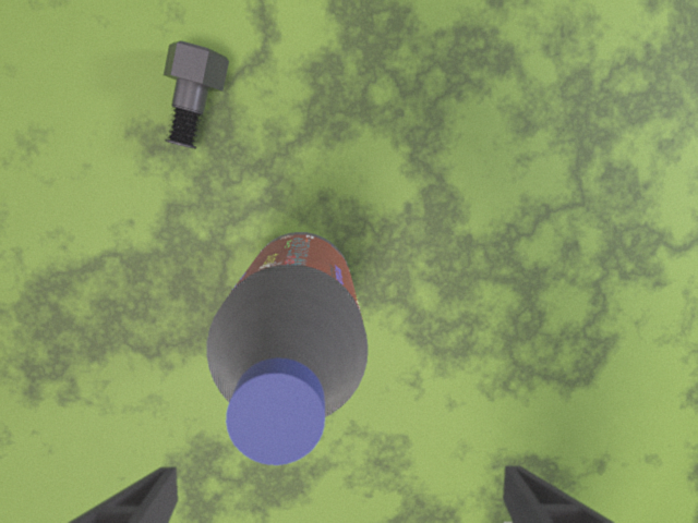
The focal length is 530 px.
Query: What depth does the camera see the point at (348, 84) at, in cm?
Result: about 33.6 centimetres
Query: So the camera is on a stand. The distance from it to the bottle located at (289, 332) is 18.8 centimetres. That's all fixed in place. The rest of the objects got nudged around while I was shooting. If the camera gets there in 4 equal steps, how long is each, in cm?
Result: 4.7 centimetres
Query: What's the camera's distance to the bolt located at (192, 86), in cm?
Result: about 30.8 centimetres
